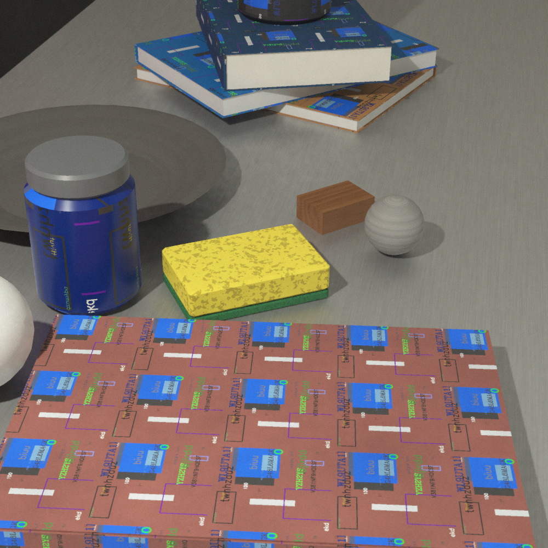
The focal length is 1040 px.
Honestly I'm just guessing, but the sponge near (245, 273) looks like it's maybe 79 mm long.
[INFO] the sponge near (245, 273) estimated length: 99 mm.
